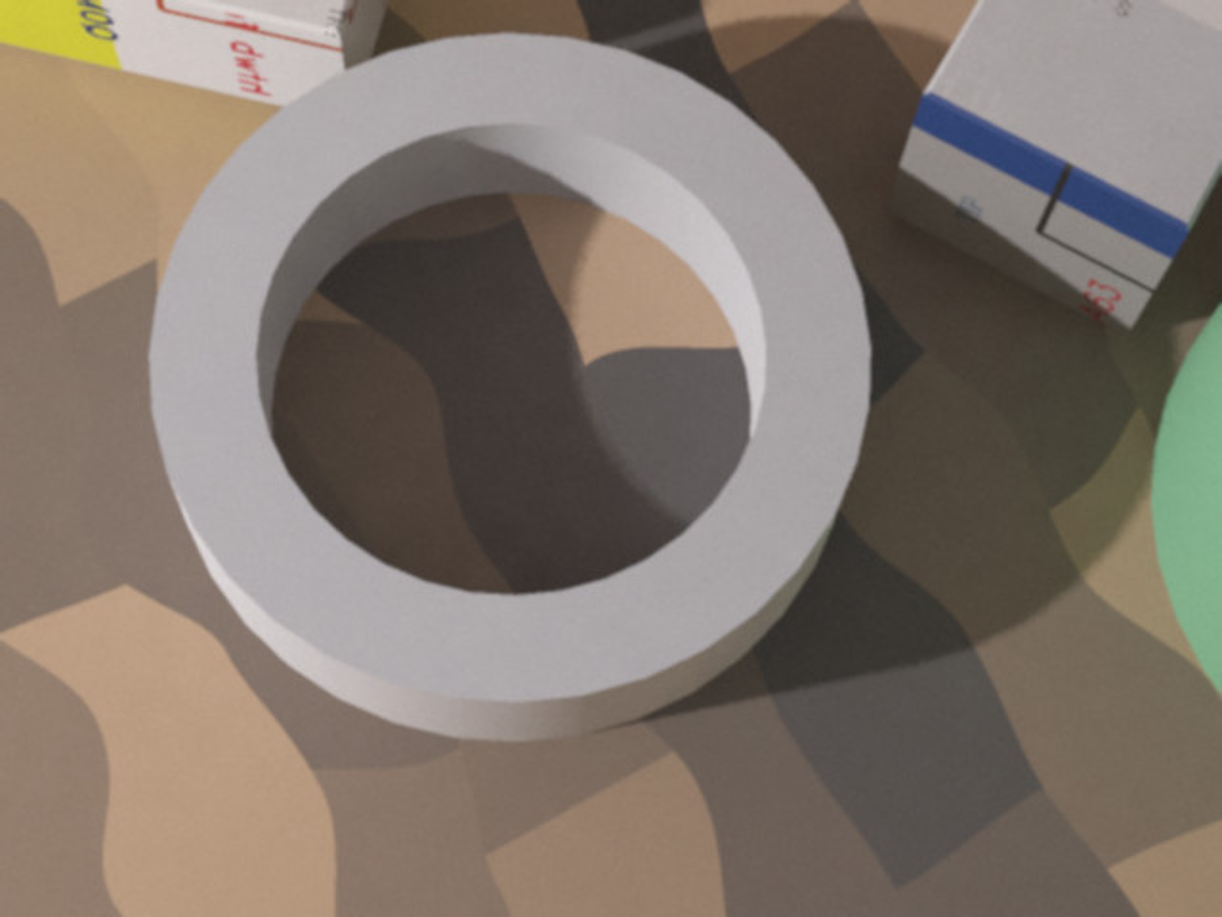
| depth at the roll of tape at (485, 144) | 39 cm |
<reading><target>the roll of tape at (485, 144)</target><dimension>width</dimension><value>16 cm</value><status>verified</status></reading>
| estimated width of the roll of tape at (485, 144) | 16 cm |
